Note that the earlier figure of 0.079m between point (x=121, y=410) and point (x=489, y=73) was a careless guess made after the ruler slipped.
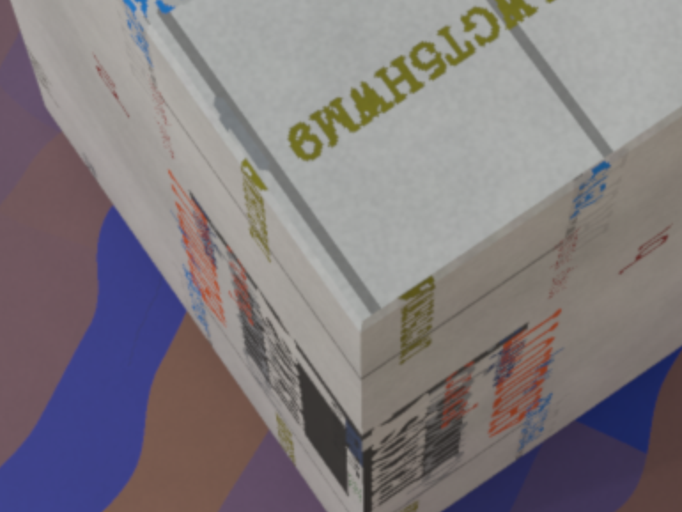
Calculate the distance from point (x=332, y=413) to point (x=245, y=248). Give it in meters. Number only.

0.032

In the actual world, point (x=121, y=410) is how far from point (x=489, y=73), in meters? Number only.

0.165

